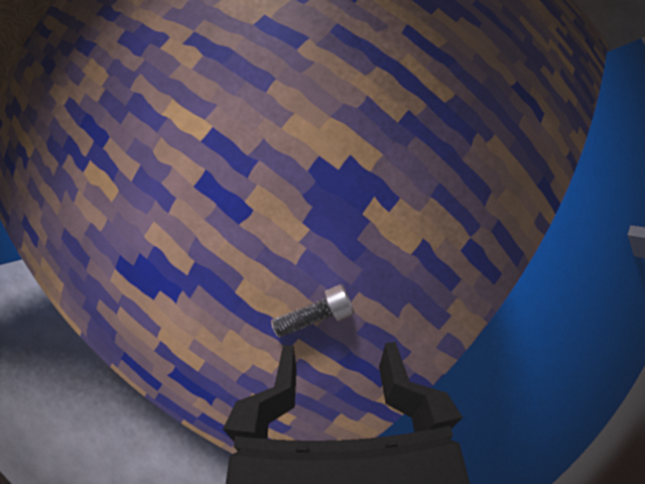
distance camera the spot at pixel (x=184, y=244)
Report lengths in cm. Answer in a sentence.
Seen from the camera, the spot at pixel (x=184, y=244) lies at a depth of 20.1 cm.
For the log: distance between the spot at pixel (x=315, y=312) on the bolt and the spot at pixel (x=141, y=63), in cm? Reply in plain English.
Straight-line distance, the spot at pixel (x=315, y=312) on the bolt to the spot at pixel (x=141, y=63): 27.6 cm.
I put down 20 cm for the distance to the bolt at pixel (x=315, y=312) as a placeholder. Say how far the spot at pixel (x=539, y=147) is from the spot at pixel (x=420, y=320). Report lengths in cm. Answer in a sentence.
As the crow flies, the spot at pixel (x=539, y=147) to the spot at pixel (x=420, y=320) is 21.1 cm.
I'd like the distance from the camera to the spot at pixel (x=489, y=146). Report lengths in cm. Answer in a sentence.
The spot at pixel (x=489, y=146) is at a depth of 19.9 cm.
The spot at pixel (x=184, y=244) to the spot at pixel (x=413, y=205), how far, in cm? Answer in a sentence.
In the real scene, the spot at pixel (x=184, y=244) and the spot at pixel (x=413, y=205) are separated by 18.6 cm, point to point.
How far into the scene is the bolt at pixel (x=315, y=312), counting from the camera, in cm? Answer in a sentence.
The camera sees the bolt at pixel (x=315, y=312) at a depth of 19.3 cm.
